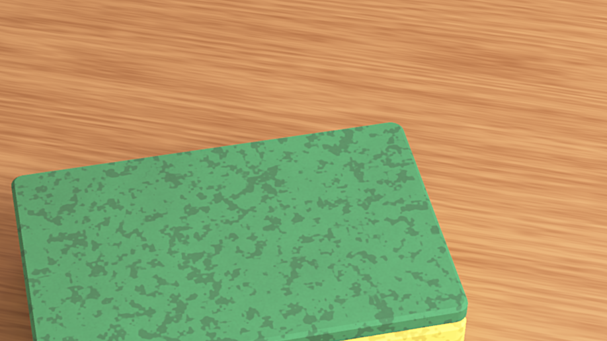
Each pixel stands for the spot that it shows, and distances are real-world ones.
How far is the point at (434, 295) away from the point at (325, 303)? 2.8cm.
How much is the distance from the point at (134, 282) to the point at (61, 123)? 10.6cm.
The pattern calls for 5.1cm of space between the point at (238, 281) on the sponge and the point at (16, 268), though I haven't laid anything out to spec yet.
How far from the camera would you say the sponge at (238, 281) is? 44.7cm.
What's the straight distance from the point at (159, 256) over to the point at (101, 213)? 2.2cm.
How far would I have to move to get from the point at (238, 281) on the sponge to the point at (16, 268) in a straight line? 8.1cm.
